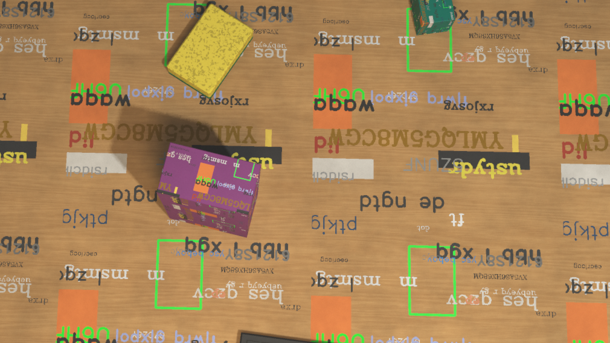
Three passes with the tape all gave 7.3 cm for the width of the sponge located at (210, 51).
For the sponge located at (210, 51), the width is 7.3 cm.
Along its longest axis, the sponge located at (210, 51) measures 11.1 cm.
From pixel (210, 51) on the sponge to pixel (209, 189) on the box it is 26.2 cm.
